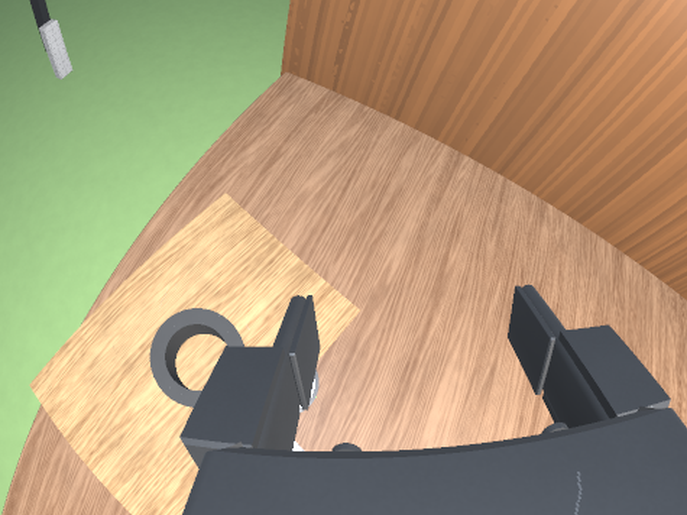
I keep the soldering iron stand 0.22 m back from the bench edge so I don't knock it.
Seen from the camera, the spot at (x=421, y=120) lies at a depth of 0.644 m.
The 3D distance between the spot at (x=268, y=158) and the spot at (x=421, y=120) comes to 0.29 m.
